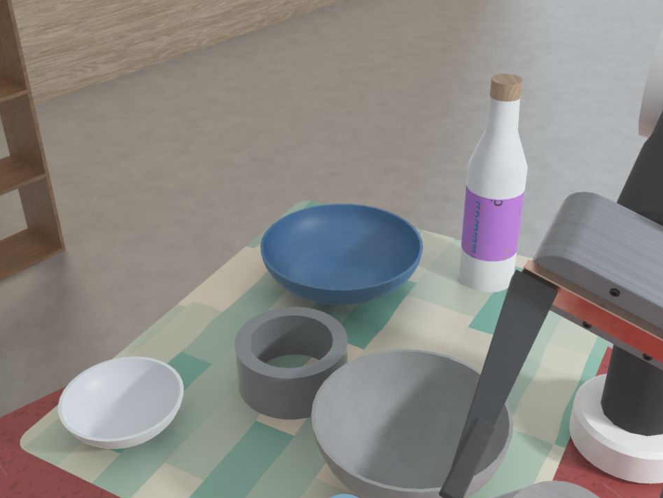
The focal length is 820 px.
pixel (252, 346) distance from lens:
75.8 cm
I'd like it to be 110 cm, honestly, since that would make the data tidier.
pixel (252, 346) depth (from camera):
75.8 cm
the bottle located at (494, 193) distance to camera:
82.2 cm
